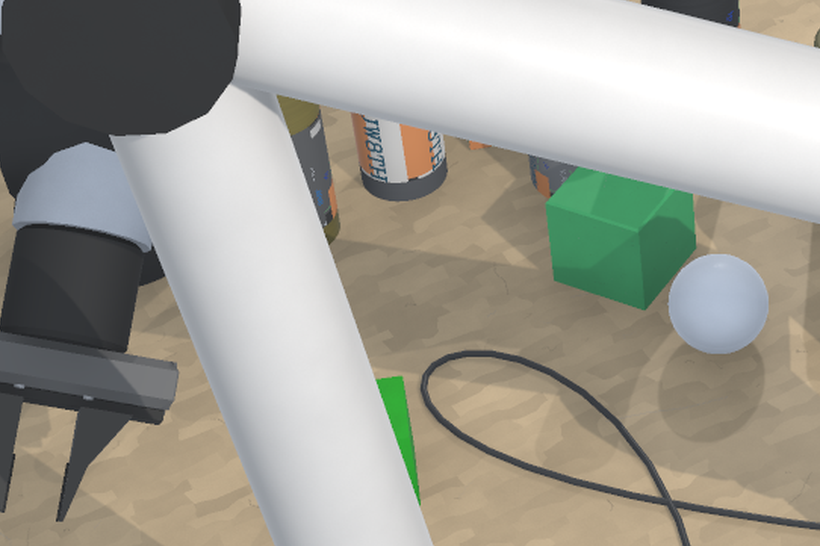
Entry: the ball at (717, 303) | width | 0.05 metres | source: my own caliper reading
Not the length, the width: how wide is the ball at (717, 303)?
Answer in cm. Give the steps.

Physical span ≈ 5.0 cm (given)
Answer: 5.0 cm
